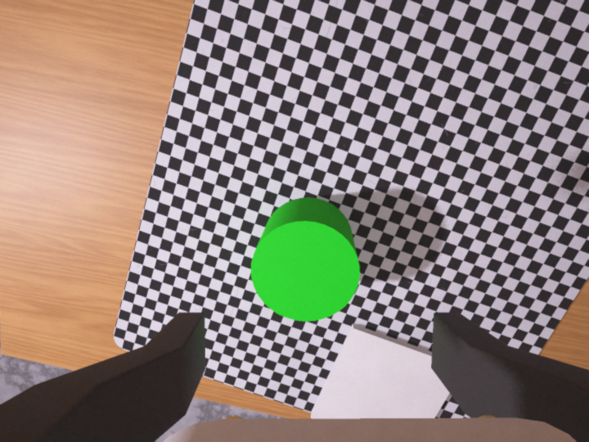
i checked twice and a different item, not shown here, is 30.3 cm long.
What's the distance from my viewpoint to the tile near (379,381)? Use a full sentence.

The camera sees the tile near (379,381) at a depth of 30.4 cm.

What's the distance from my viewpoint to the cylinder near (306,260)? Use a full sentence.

The depth of the cylinder near (306,260) is 22.7 cm.

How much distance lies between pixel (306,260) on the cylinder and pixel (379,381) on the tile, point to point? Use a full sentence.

A straight line from pixel (306,260) on the cylinder to pixel (379,381) on the tile would be 13.8 cm long.

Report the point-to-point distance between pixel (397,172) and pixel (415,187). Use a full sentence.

The vector from pixel (397,172) to pixel (415,187) has a length of 1.6 cm.

